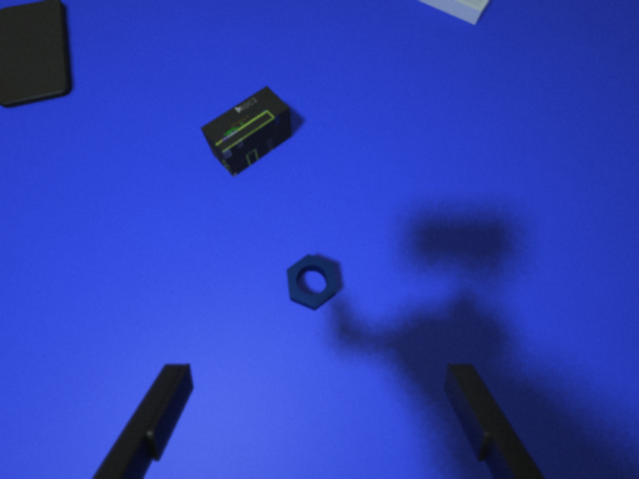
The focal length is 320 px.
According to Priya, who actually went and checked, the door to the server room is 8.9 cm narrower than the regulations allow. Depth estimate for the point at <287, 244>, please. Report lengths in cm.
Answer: 28.9 cm.
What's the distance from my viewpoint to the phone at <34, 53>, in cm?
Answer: 34.8 cm.
